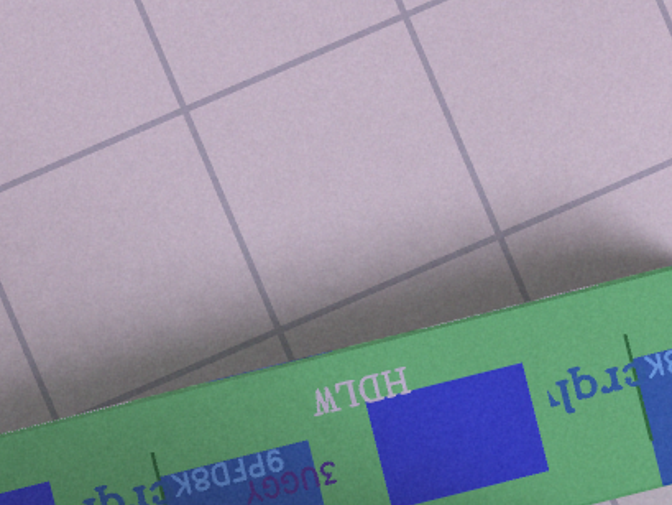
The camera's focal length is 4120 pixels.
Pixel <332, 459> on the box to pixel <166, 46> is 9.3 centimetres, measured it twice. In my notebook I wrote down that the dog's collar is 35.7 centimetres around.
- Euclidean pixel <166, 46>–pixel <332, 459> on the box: 9.3 centimetres
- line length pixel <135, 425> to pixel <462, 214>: 8.2 centimetres
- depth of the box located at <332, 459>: 78.8 centimetres
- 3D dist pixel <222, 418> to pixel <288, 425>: 1.3 centimetres
